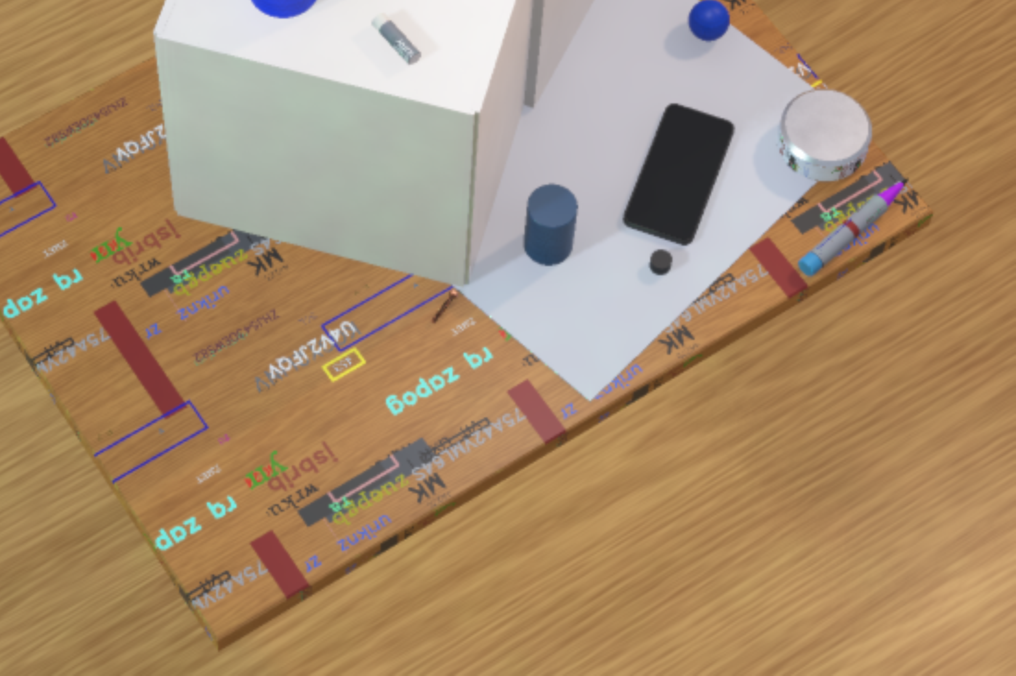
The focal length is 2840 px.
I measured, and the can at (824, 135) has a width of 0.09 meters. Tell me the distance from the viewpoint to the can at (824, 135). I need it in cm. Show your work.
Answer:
Real size = 9.0 cm (your figure)
Edge pixels: (778, 134), (870, 134)
Size in pixels = 870 - 778 = 92 px
Depth = focal length * real size / size in pixels = 2840 * 9.0 / 92 = 277.8 cm
